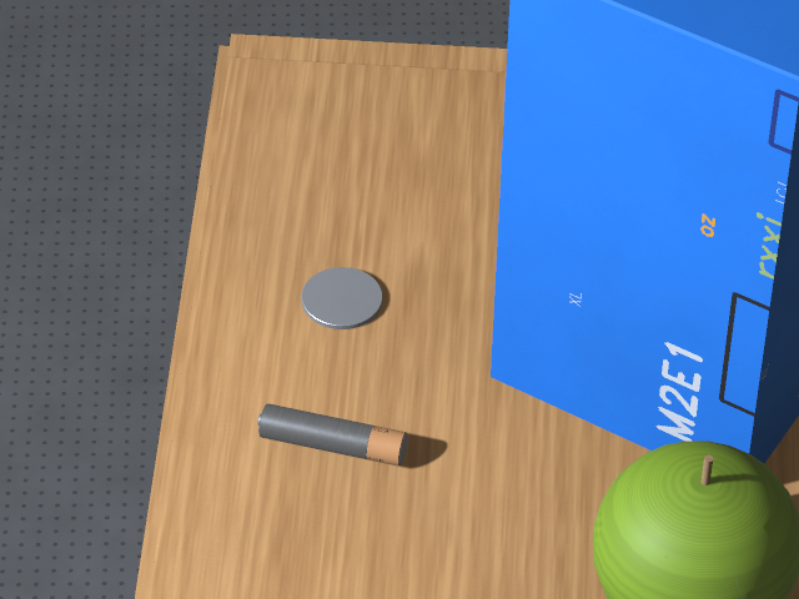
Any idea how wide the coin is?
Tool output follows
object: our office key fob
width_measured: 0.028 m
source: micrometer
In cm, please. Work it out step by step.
Distance from the camera ≈ 102.9 cm
Edges: (302, 298), (382, 298)
Span in pixels = 382 − 302 = 80 px
Focal length ≈ 3270 px
Actual span = distance from the camera × span in pixels / focal length = 102.9 × 80 / 3270 = 2.5 cm
